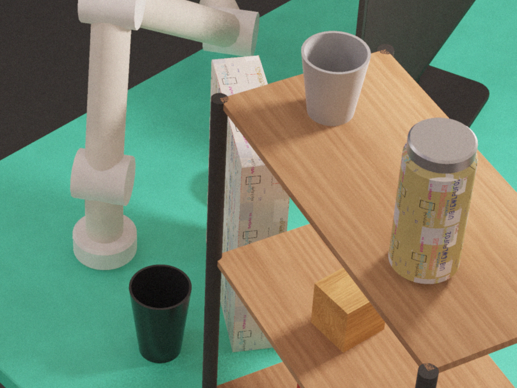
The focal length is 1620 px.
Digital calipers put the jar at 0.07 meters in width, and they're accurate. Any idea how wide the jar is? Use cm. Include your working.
Physical size = 7.0 cm (your figure)
So the width is 7.0 cm.
